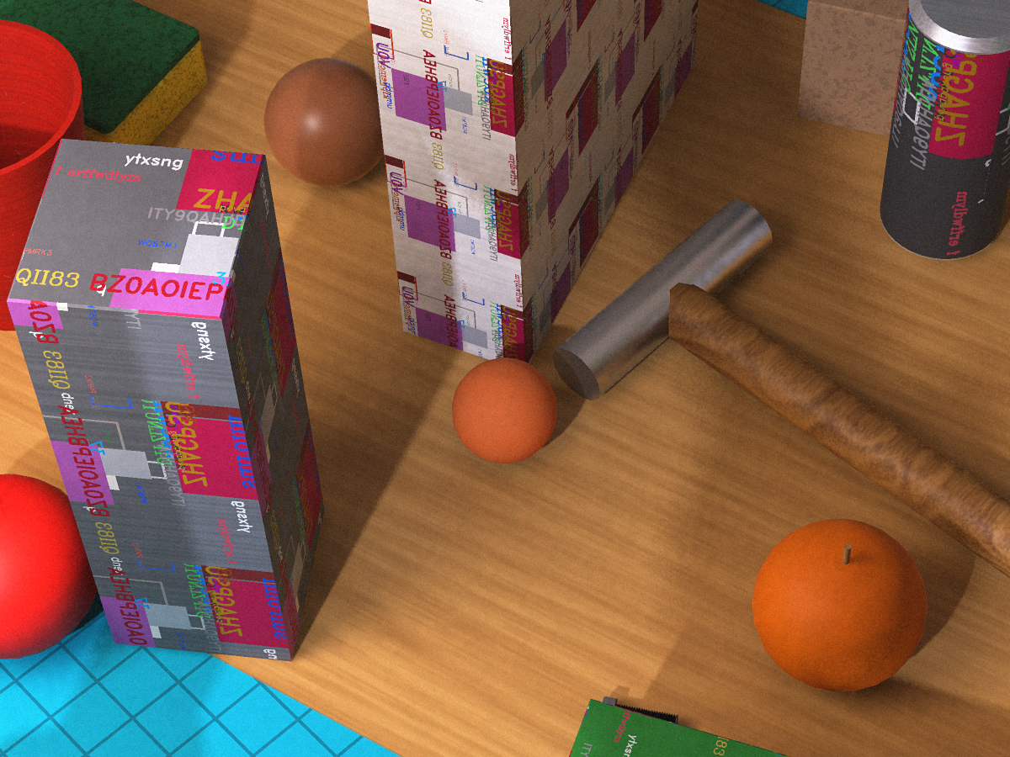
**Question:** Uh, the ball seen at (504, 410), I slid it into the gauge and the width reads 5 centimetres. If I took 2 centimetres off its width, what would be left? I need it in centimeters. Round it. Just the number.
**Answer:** 3

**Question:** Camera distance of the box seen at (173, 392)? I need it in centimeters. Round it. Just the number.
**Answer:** 95

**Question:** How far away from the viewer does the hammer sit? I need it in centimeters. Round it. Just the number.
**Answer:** 117

